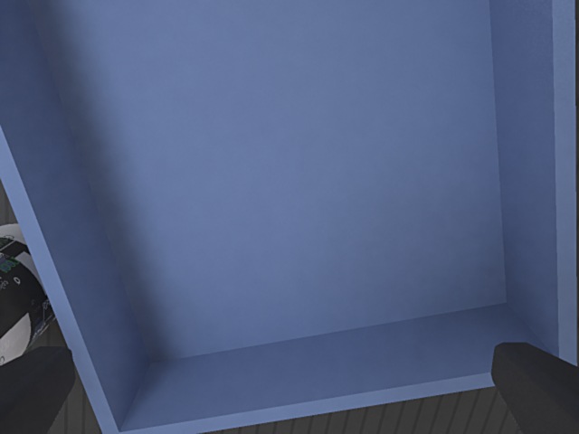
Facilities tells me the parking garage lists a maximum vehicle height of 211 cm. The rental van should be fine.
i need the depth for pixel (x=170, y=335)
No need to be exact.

27 cm.

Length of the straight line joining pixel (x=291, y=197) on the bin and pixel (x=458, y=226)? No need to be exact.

9 cm.

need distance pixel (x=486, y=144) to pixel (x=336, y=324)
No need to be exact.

12 cm.

